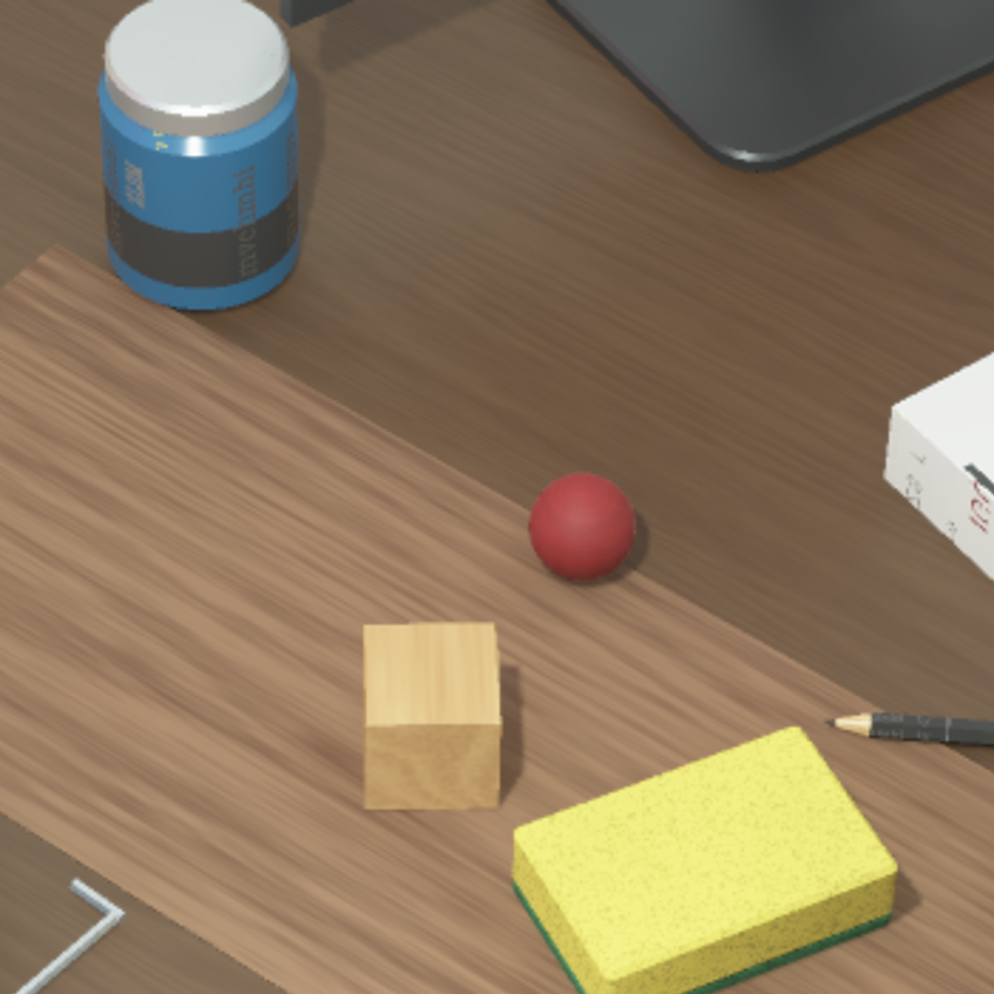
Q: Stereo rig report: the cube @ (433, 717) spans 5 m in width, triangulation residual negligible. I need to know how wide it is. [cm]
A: It looks closer to 5 cm, so I'd double-check that 5 m.
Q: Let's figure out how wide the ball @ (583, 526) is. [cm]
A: 4 cm
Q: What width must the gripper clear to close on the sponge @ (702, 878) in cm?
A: 8 cm
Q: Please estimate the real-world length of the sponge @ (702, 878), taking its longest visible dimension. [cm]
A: 12 cm
